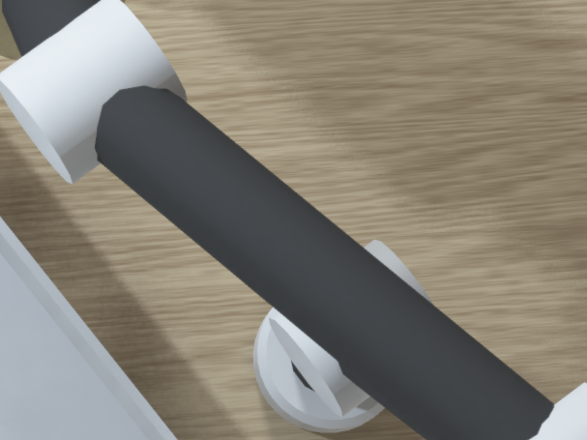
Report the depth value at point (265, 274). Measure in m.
1.65 meters

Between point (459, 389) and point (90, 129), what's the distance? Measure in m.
0.19 meters

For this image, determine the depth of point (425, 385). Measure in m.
1.63 meters

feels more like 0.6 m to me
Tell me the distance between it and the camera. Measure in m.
1.63 meters

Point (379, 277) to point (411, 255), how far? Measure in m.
0.36 meters

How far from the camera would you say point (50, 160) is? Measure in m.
1.72 meters

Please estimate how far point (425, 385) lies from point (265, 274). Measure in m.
0.08 meters

